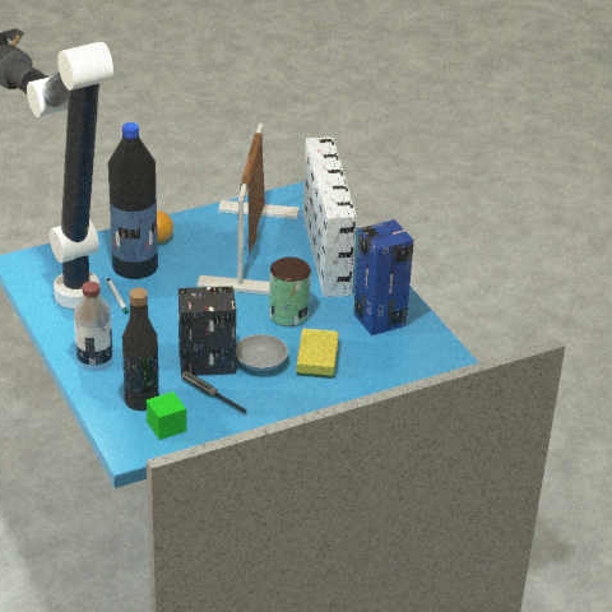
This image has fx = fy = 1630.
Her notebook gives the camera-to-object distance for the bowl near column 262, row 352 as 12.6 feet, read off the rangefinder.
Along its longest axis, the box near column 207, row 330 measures 0.7 feet.
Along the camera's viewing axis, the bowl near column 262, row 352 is 12.6 feet out.
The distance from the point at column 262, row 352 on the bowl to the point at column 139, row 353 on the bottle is 1.2 feet.
